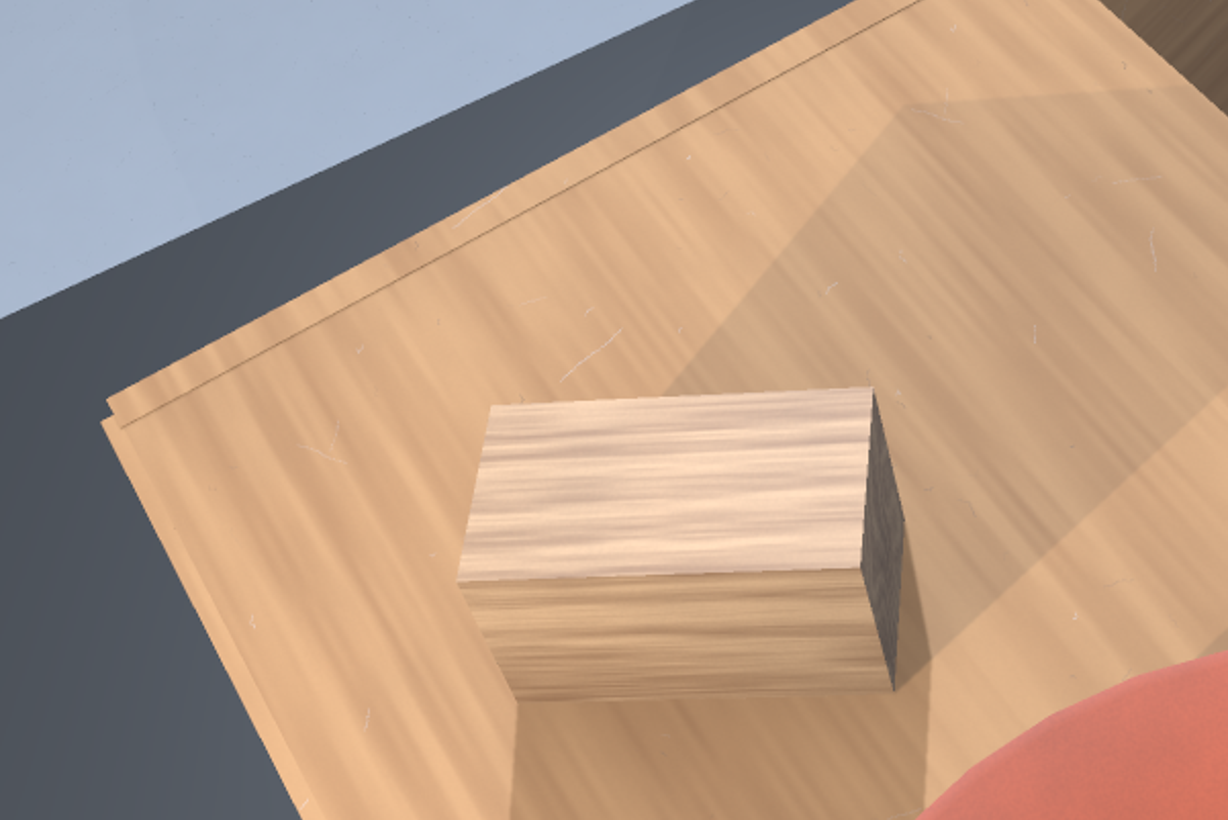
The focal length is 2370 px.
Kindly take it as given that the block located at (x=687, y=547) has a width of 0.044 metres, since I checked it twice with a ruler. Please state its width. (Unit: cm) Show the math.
Actual size = 4.4 cm, as given
Answer: 4.4 cm
